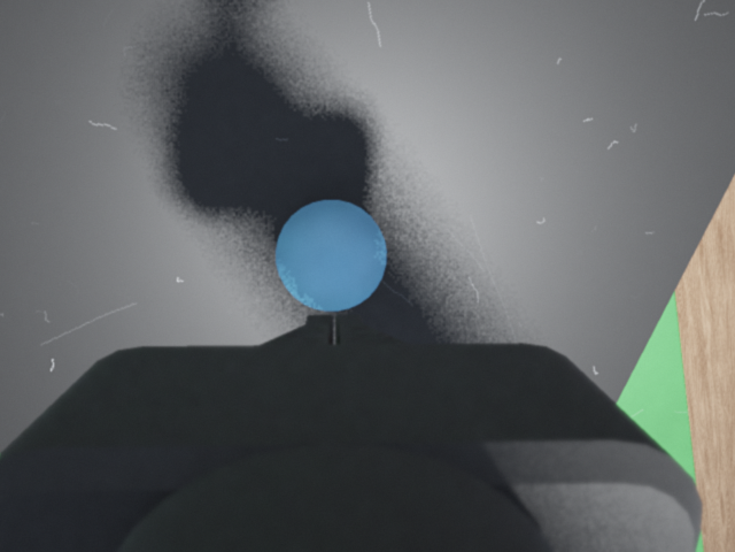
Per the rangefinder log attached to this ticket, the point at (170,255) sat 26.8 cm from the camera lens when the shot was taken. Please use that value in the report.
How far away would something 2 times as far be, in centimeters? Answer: 53.6 cm
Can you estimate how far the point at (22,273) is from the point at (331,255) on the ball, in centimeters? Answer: 18.1 cm
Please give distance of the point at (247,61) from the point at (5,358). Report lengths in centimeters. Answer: 22.2 cm
